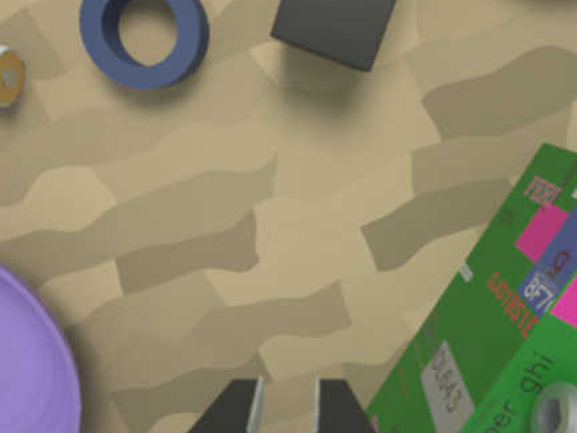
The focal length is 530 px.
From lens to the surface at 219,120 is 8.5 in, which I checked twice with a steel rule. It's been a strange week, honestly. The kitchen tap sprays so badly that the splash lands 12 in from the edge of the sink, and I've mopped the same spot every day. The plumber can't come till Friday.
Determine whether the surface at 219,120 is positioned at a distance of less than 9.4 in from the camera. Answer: Yes.
